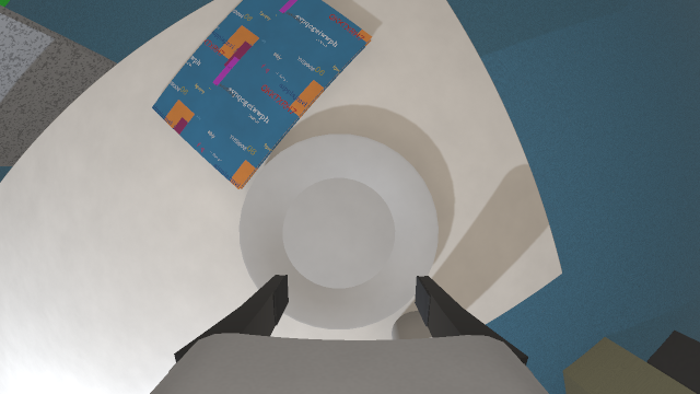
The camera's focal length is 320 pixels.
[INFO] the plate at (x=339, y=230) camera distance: 37.7 centimetres
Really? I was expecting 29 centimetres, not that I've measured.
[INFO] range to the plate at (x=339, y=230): 37.7 centimetres
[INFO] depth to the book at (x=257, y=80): 35.3 centimetres
